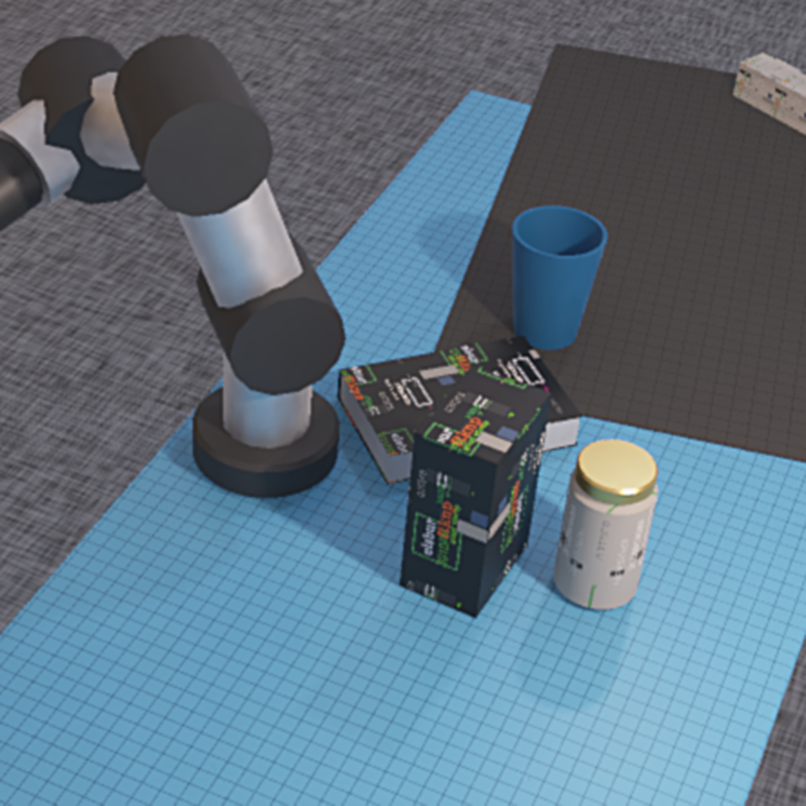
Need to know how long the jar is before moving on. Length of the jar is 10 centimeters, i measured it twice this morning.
10 centimeters end to end.
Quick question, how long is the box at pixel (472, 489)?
14 centimeters.
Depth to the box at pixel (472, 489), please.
97 centimeters.
